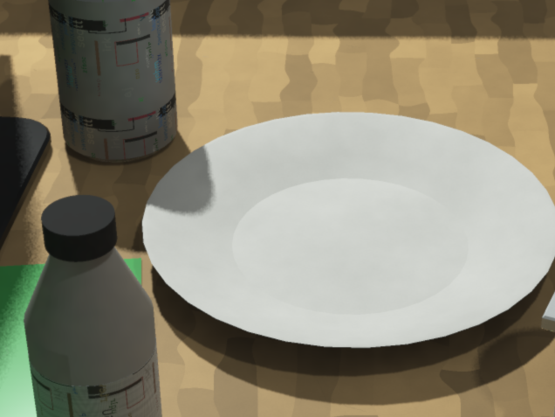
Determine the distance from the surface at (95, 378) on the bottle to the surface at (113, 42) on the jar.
roughly 0.336 metres

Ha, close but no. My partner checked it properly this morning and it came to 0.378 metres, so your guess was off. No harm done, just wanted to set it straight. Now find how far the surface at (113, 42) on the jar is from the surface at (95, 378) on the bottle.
0.378 metres

